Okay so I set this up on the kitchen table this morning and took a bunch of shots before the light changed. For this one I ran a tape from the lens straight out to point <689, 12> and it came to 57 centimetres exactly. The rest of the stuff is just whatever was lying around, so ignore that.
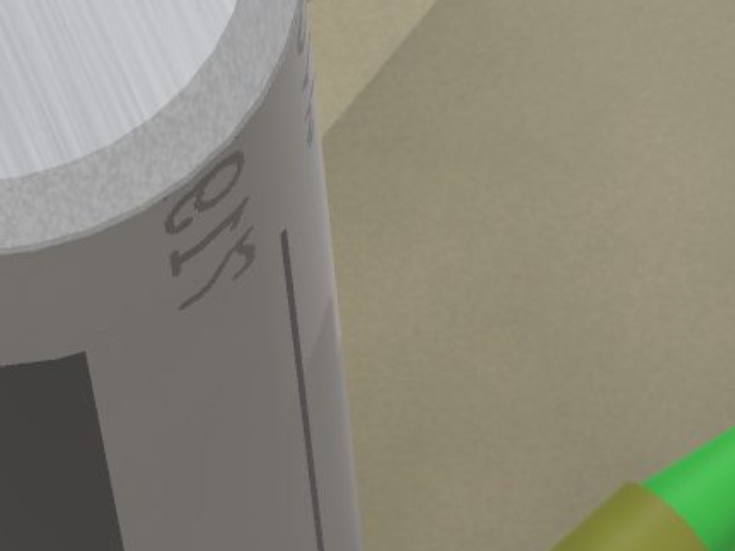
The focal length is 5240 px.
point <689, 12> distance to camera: 57 centimetres.
